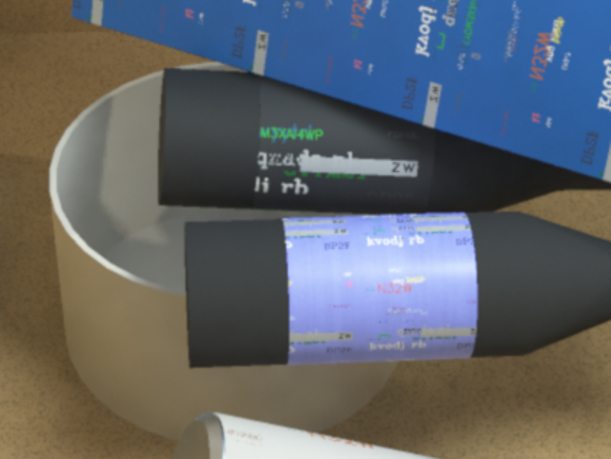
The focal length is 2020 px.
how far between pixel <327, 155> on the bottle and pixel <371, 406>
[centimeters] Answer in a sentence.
I get 14.6 cm.

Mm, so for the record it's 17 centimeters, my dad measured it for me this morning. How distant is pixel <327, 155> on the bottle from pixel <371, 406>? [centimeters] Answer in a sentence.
I get 17 cm.

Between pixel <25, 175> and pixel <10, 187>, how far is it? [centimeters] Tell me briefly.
Straight line: 1.4 cm.

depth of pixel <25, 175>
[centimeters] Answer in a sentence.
That's 123.6 cm.

